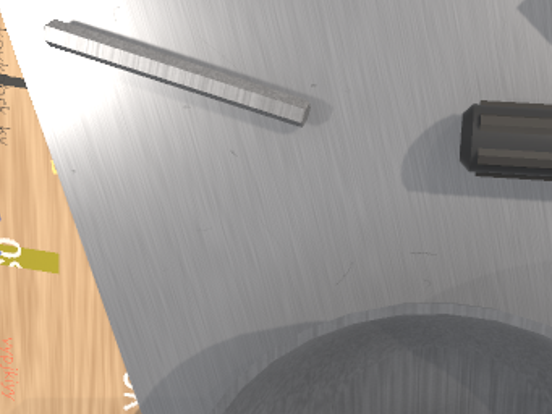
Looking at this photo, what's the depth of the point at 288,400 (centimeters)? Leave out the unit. 19.5
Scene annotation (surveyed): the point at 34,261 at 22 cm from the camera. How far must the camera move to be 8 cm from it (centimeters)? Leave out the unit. 14
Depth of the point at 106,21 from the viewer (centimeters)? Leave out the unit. 18.8
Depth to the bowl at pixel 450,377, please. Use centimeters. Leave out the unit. 18.3
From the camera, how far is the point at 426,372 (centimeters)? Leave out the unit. 18.5
